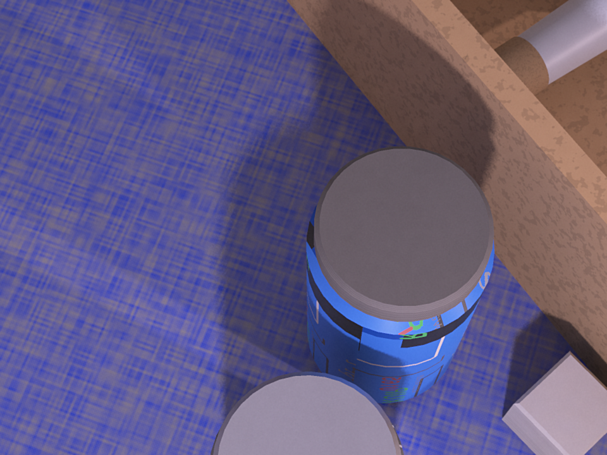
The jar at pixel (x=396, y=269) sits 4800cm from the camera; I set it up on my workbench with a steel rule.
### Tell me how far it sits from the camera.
About 39.9cm, going by the photo. Is 4800cm a typo?

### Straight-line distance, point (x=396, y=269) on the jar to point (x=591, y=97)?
23.2cm

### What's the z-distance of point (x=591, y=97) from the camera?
58cm

